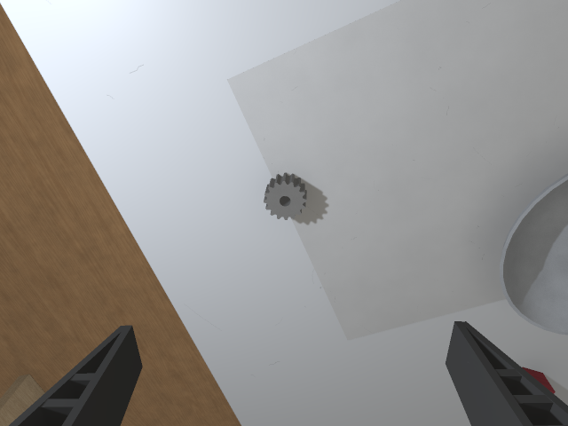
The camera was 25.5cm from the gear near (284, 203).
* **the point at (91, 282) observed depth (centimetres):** 105.6
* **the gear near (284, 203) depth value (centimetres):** 25.5
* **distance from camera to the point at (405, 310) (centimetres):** 30.2
